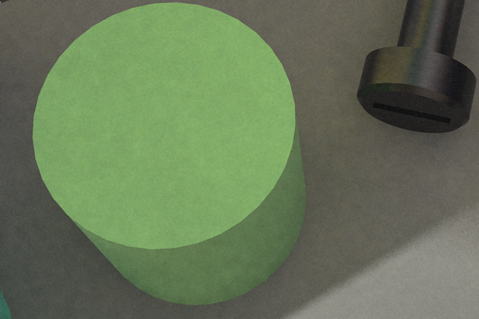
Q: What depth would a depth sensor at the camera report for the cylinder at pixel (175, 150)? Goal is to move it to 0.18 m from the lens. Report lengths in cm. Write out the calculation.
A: Actual size ≈ 5.6 cm
Edges: (87, 235), (279, 61)
Apparent size = sqrt((279 - 87)^2 + (235 - 61)^2) = 259 px
Focal length ≈ 1100 px
Depth = focal length * actual size / apparent size = 1100 * 5.6 / 259 = 23.8 cm
